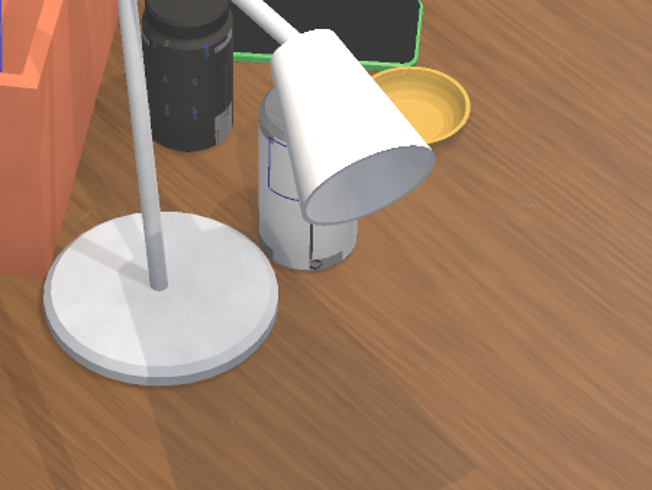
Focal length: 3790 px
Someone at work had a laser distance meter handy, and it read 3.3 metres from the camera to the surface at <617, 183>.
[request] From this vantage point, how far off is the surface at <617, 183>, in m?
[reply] 3.3
